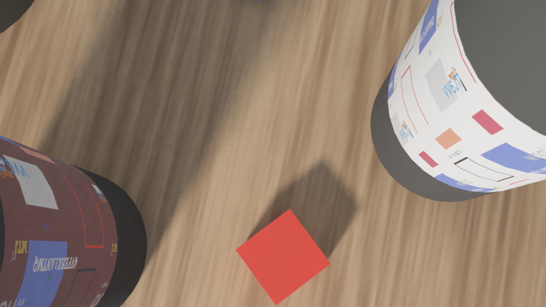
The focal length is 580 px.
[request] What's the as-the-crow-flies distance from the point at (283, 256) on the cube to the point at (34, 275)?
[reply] 0.093 m
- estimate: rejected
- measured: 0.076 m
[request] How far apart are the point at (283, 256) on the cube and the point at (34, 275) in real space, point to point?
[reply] 0.076 m
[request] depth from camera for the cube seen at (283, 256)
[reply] 0.163 m
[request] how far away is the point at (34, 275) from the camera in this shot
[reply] 0.102 m
